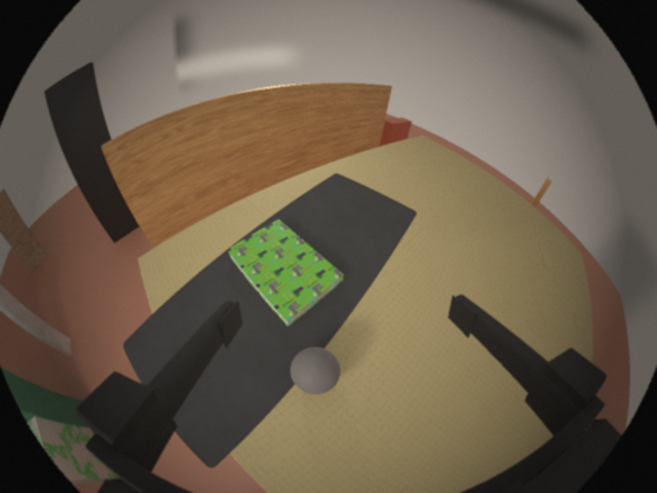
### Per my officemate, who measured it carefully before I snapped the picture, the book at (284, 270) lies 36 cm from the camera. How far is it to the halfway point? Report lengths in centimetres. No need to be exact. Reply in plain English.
It works out to 18 cm.

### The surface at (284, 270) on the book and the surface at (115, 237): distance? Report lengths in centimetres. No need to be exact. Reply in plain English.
The Euclidean distance from the surface at (284, 270) on the book to the surface at (115, 237) measures 198 cm.

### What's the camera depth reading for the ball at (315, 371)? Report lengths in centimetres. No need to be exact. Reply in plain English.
Seen from the camera, the ball at (315, 371) lies at a depth of 22 cm.

